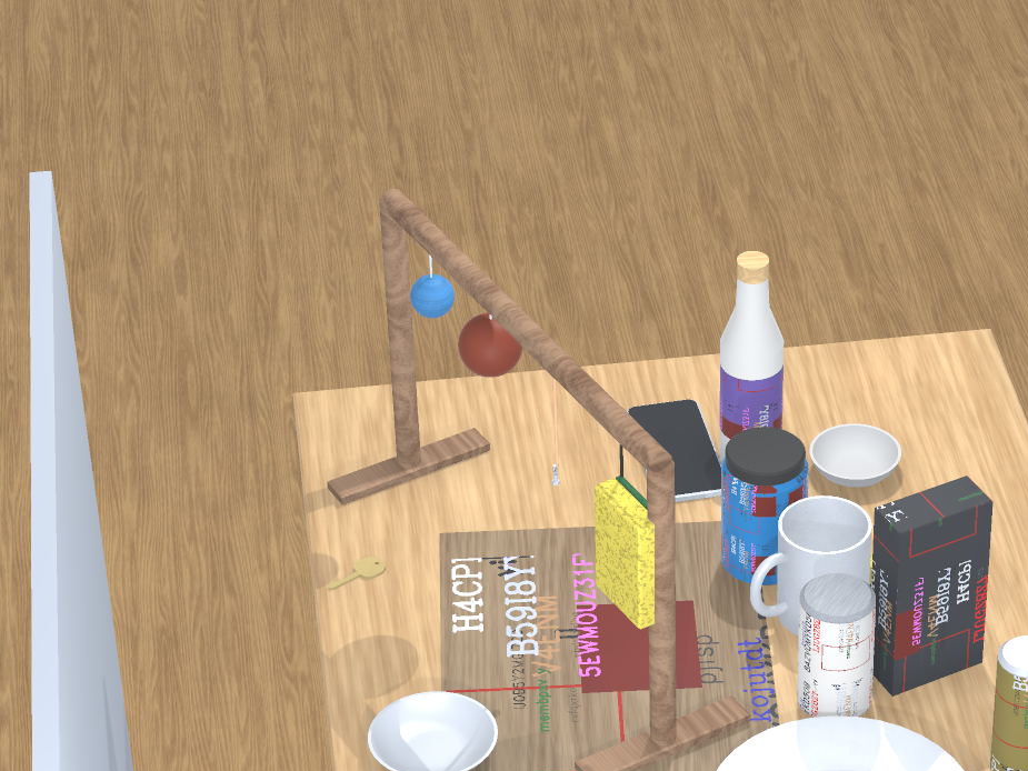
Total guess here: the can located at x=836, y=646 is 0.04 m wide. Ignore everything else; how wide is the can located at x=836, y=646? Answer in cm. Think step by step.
Depth ≈ 293.2 cm
Endpoints: (798, 644), (873, 646)
Span in pixels = √((873 − 798)² + (646 − 644)²) = 75 px
Focal length ≈ 3400 px
True span = depth × span in pixels / focal length = 293.2 × 75 / 3400 = 6.5 cm
